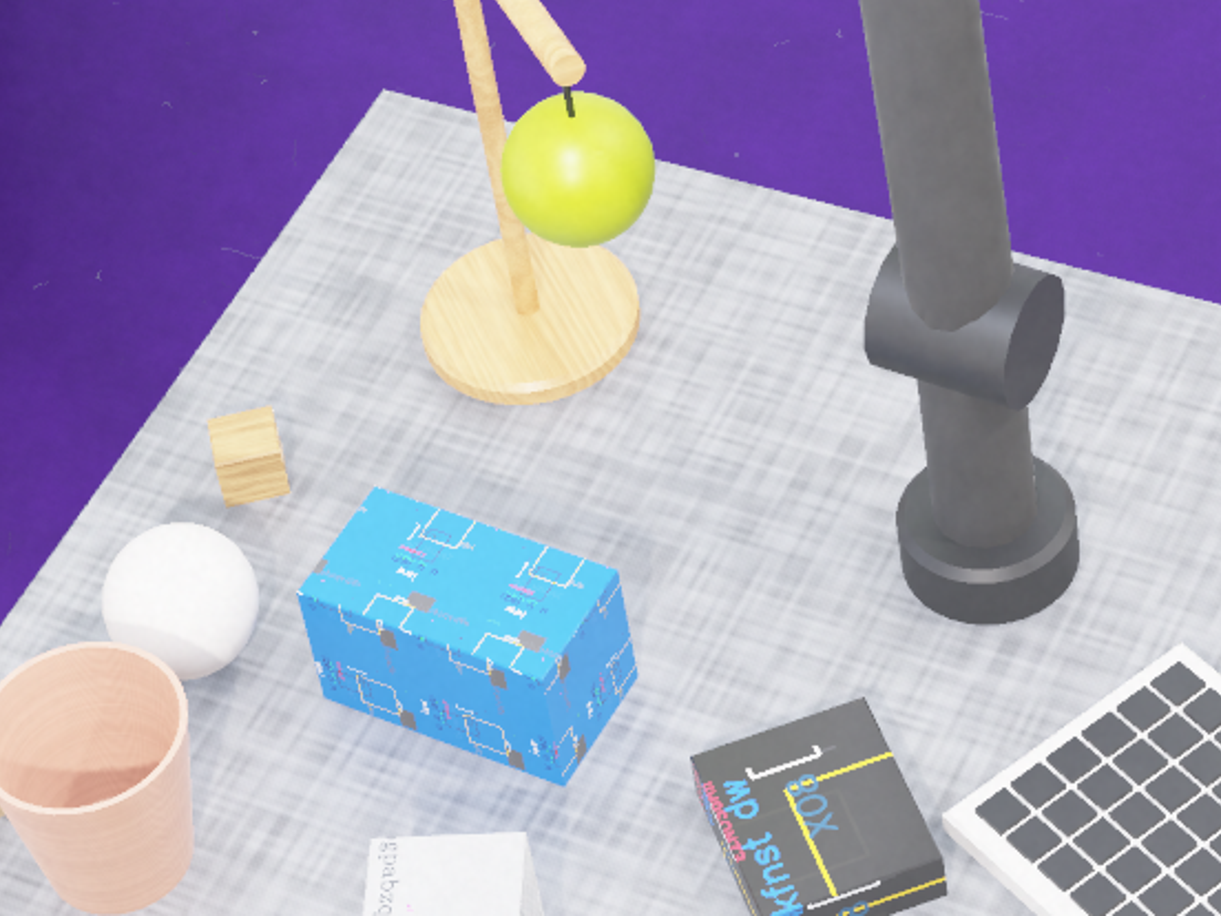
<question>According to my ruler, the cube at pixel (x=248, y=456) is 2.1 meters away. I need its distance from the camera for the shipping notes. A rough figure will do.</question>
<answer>2.1 meters.</answer>
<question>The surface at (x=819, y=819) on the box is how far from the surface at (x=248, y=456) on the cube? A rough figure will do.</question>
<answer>0.3 meters.</answer>
